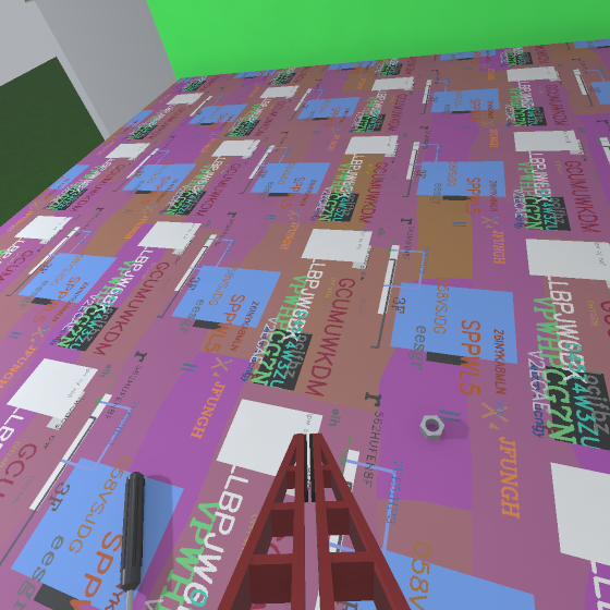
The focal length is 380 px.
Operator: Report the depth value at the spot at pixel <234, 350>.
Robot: 30.6 cm
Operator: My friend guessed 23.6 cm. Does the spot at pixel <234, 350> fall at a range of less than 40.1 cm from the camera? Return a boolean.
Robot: true
